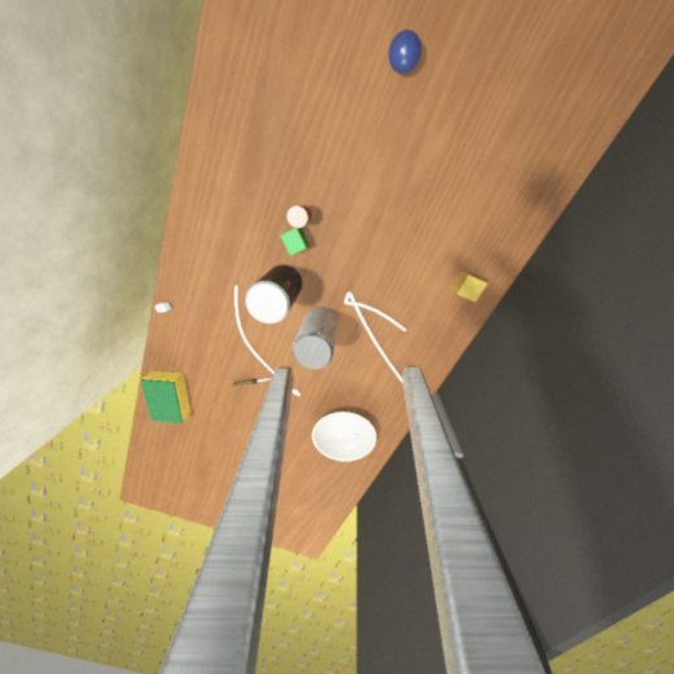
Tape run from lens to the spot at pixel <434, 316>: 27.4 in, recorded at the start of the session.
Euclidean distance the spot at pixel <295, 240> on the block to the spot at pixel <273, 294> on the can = 5.3 in
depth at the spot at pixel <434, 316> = 27.4 in
